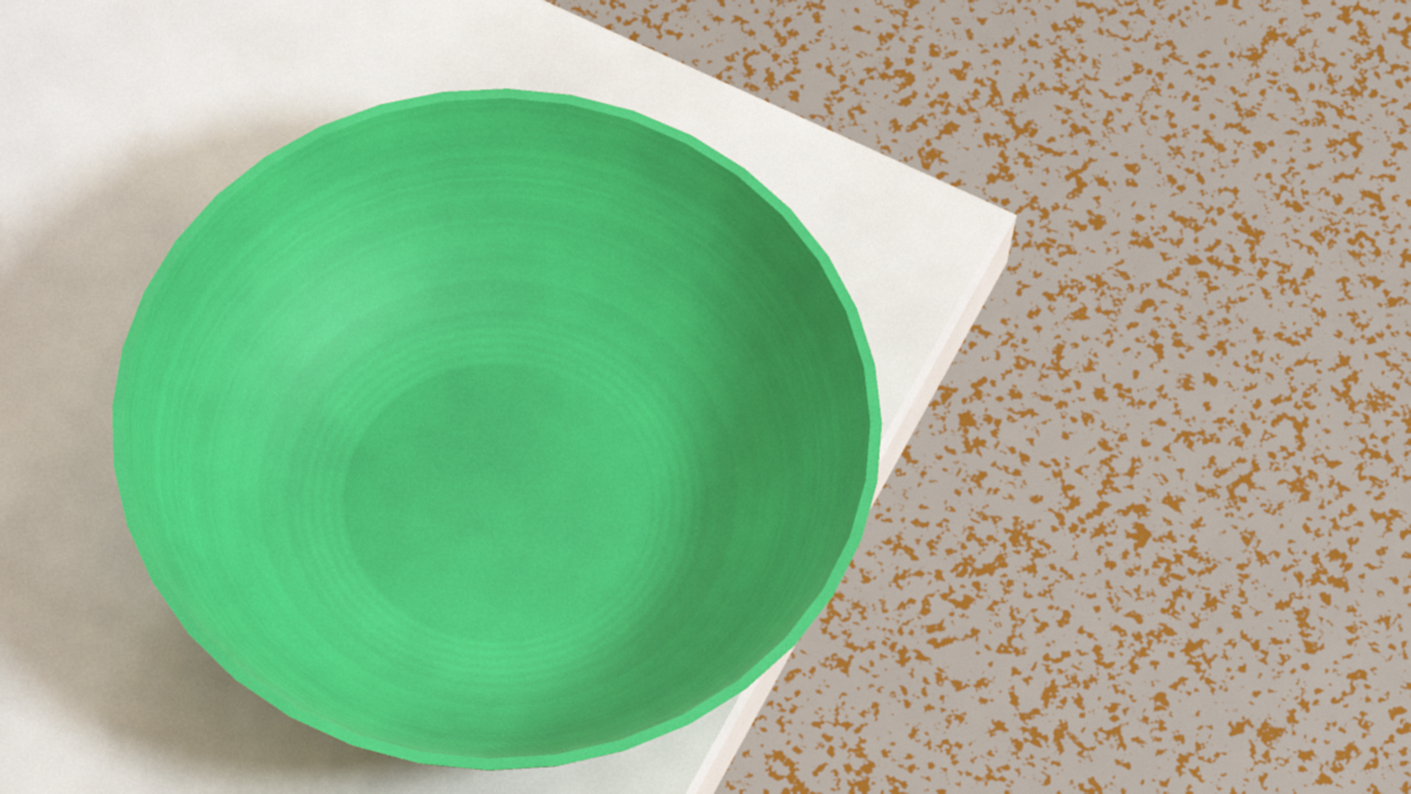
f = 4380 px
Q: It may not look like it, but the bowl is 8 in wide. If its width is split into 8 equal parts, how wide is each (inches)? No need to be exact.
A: 1 in
